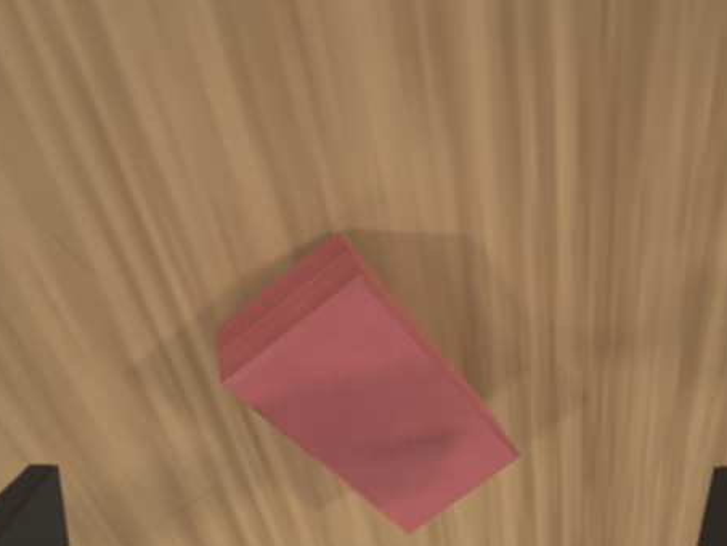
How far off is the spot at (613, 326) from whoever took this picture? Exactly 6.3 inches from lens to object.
6.3 inches, as you mentioned.

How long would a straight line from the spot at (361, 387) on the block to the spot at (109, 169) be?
I get 2.4 inches.

